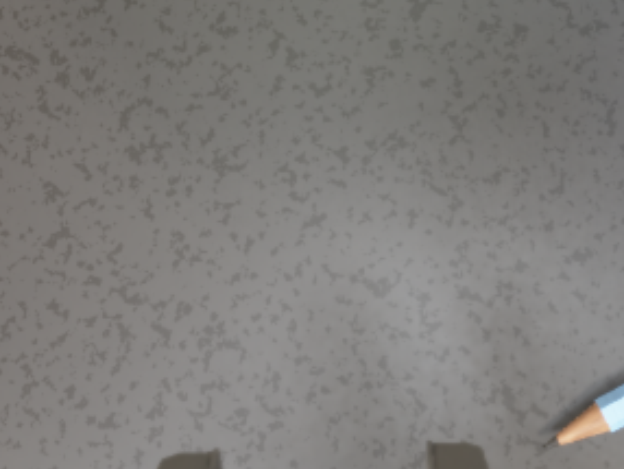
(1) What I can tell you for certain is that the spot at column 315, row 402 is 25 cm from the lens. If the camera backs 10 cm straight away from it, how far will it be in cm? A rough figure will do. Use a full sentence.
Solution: That comes to 35 cm.
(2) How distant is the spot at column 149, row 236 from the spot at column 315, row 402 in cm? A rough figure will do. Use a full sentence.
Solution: The Euclidean distance from the spot at column 315, row 402 to the spot at column 149, row 236 measures 8 cm.
